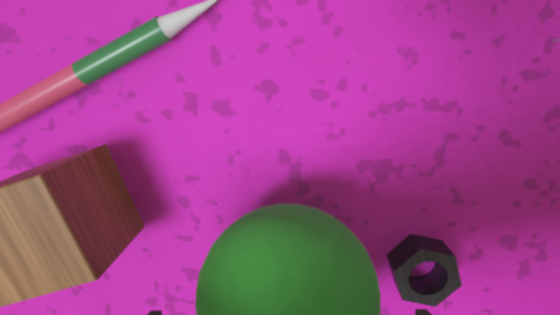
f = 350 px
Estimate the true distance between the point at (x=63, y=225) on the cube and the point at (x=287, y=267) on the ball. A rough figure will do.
8cm
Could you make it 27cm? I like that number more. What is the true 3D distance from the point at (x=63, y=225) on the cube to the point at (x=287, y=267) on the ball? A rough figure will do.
8cm
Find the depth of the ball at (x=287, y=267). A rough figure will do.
10cm
